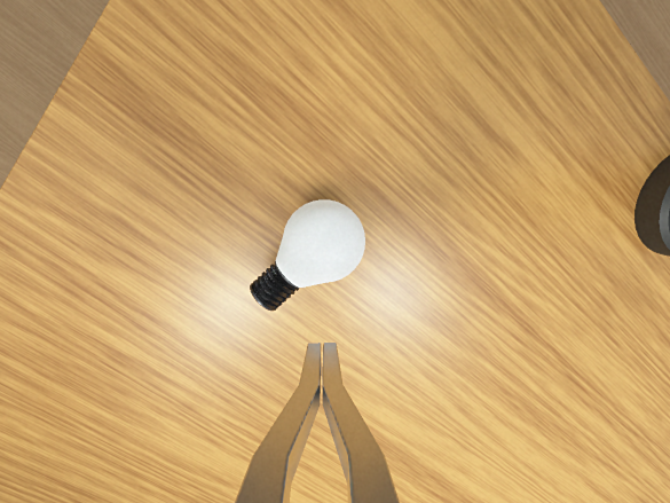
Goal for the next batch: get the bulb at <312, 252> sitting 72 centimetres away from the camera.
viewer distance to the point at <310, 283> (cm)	18
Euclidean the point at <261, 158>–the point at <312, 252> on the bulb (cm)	8
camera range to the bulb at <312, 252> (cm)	16
